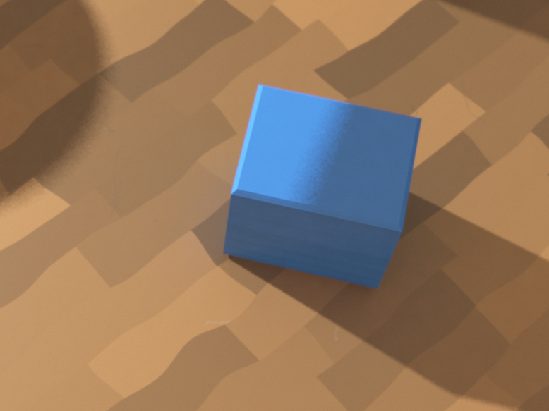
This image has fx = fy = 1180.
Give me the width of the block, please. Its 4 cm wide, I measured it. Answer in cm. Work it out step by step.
Physical size: about 4.0 cm (as stated)
So the width is 4.0 cm.
